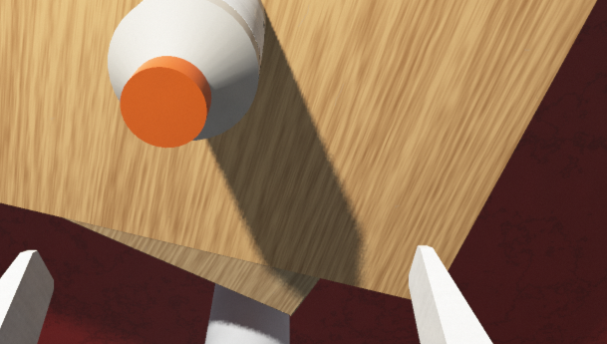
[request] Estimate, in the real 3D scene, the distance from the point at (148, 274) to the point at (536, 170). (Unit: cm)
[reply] 85.4 centimeters
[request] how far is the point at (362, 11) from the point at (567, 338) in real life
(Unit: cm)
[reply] 126.2 centimeters
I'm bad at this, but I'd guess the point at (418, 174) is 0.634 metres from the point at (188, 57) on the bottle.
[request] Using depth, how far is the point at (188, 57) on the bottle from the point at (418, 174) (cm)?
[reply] 20.1 centimeters
